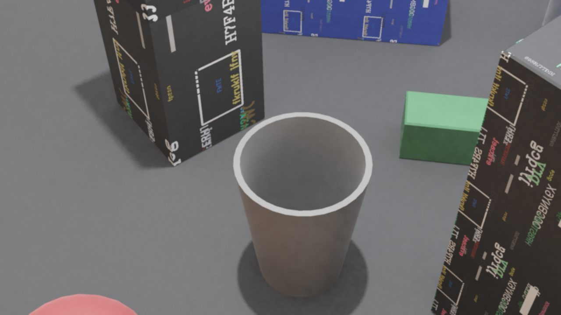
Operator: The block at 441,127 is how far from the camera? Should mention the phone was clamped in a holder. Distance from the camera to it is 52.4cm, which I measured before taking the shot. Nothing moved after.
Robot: 52.4cm
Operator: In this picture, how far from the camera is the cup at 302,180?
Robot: 47.7cm
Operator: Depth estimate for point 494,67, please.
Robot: 62cm
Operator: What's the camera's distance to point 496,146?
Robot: 34.3cm
